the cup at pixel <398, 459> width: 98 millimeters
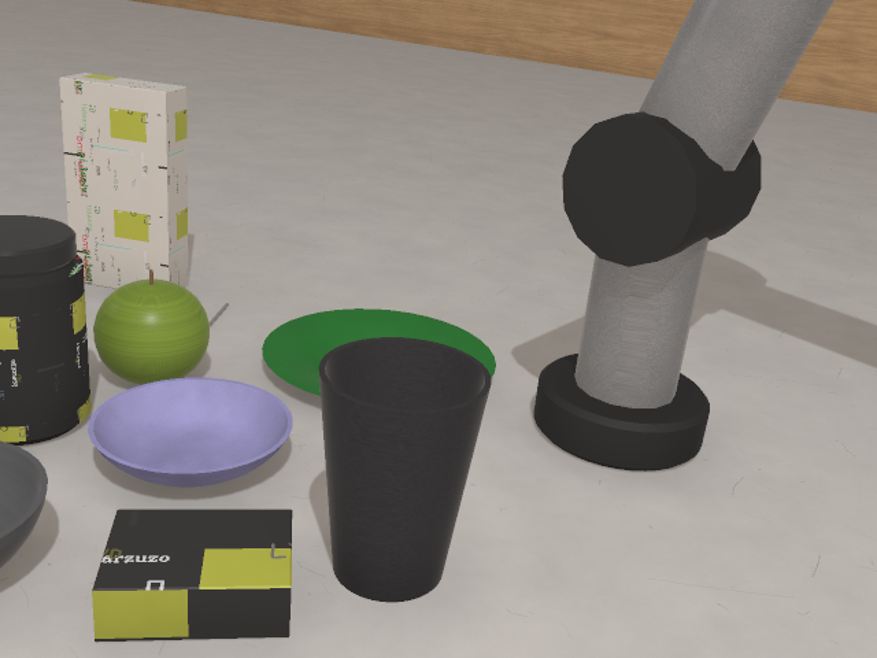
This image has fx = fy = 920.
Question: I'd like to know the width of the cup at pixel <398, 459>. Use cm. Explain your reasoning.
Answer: Actual size ≈ 9.8 cm (from the question)
There's nothing to calculate: the width is 9.8 cm.
